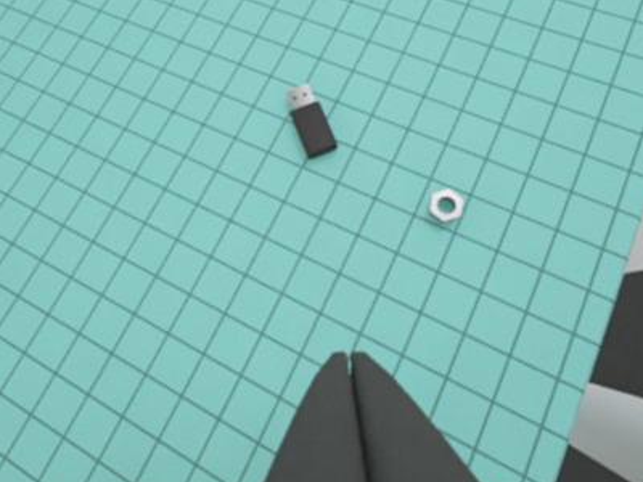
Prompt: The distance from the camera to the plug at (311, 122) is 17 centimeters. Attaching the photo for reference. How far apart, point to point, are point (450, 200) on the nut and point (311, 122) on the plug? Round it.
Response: Around 7 centimeters.

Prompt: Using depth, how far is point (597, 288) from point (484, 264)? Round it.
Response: Around 4 centimeters.

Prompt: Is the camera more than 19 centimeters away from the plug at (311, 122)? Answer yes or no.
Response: No.

